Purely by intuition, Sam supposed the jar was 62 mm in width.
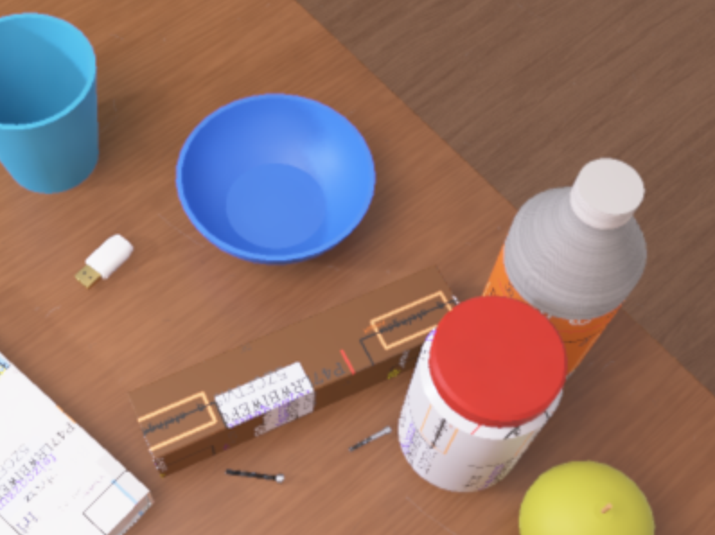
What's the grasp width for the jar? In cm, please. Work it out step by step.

Depth: about 46.8 cm
Edge pixels: (415, 372), (548, 416)
Size in pixels = sqrt((548 - 415)^2 + (416 - 372)^2) = 140 px
Focal length: about 970 px
Actual size = depth * size in pixels / focal length = 46.8 * 140 / 970 = 6.8 cm
